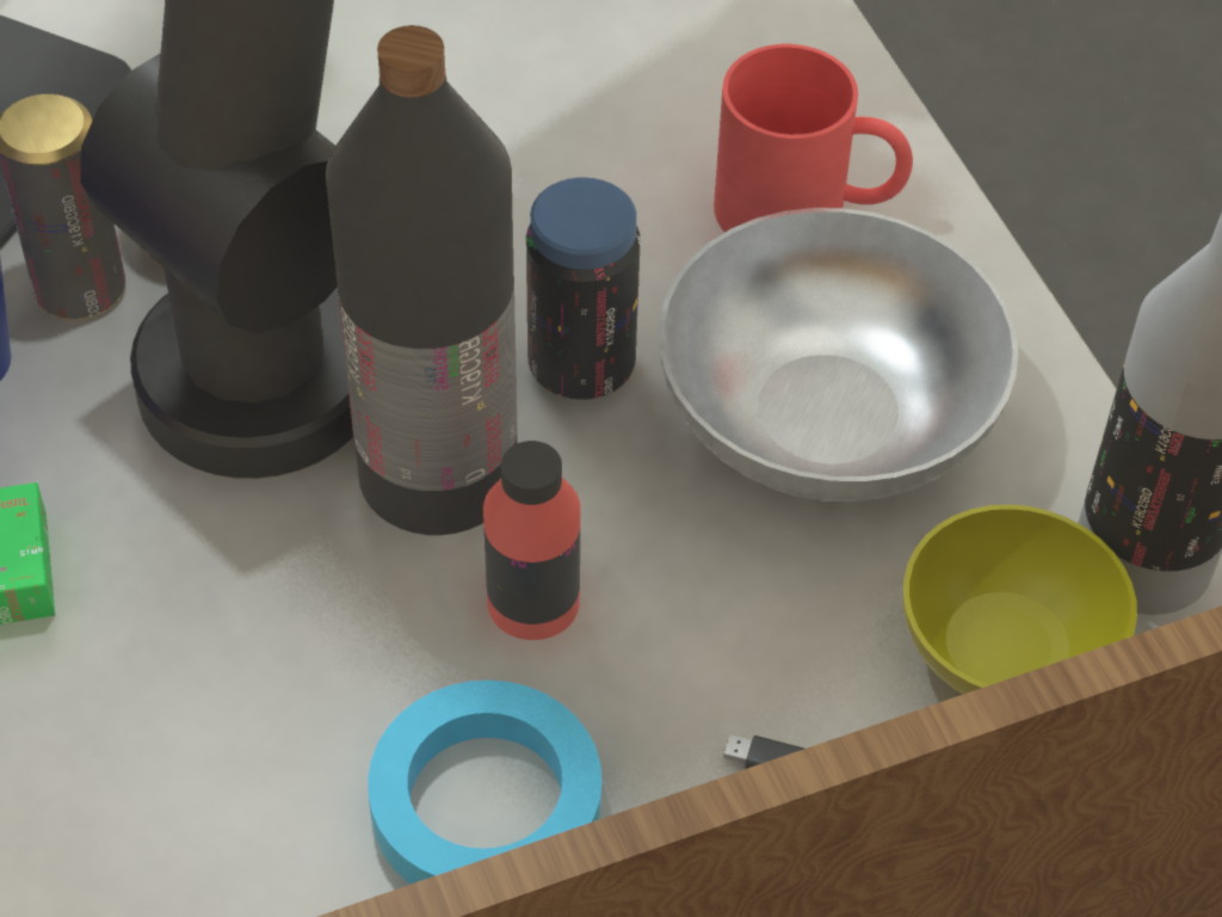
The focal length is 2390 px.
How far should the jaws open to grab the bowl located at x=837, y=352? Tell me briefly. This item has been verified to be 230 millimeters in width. The bowl located at x=837, y=352 measures 230 millimeters across.
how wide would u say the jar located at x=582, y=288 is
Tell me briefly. Edge to edge, the jar located at x=582, y=288 spans 71 millimeters.
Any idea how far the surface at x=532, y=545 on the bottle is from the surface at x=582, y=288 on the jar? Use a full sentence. Measured point to point, the surface at x=532, y=545 on the bottle and the surface at x=582, y=288 on the jar are 189 millimeters apart.
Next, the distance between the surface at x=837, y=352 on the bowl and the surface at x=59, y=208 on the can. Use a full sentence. As the crow flies, the surface at x=837, y=352 on the bowl to the surface at x=59, y=208 on the can is 525 millimeters.
